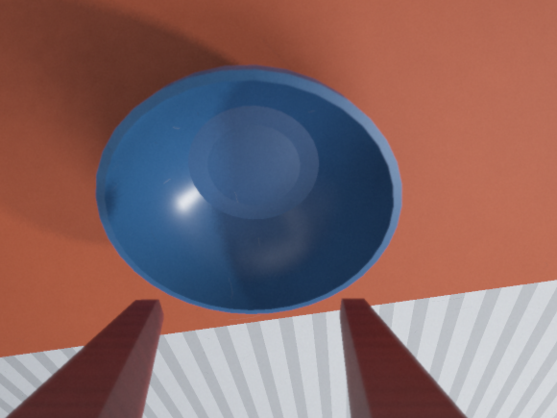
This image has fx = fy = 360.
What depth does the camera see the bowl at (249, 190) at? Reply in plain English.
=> Around 175 millimeters.
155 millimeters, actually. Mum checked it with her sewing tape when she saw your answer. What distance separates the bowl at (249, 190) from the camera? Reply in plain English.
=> Based on your figure, 155 millimeters.
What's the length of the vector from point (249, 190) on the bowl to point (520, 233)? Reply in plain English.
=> 136 millimeters
